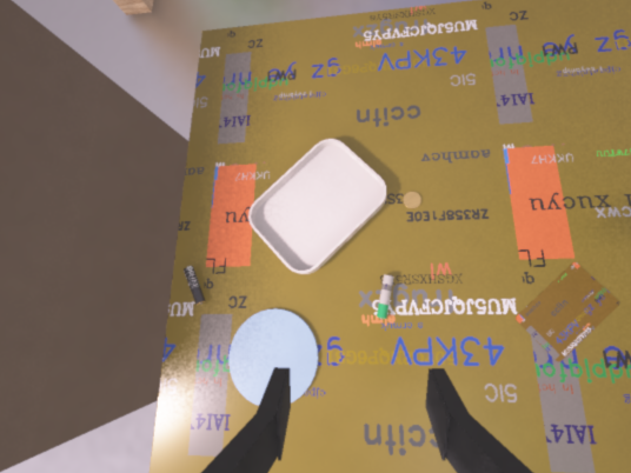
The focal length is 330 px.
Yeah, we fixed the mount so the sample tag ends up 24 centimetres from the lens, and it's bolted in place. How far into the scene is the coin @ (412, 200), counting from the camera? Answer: 35.5 centimetres
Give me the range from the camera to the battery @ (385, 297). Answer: 33.6 centimetres
